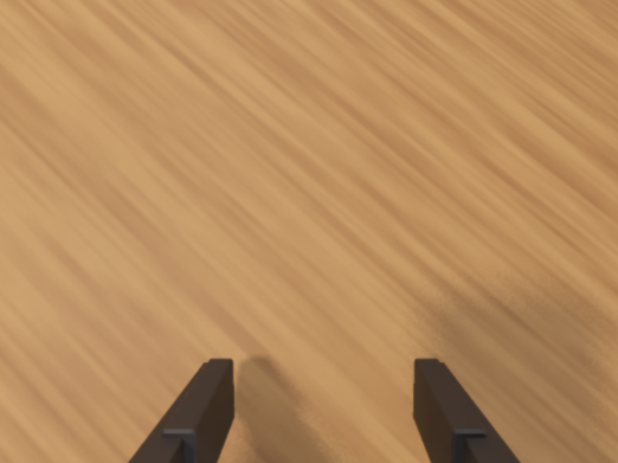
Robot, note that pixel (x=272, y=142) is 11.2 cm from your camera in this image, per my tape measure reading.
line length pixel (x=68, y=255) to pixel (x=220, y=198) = 4.2 cm
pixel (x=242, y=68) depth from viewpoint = 11.8 cm
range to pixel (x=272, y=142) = 11.2 cm
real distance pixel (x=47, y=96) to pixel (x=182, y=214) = 5.5 cm
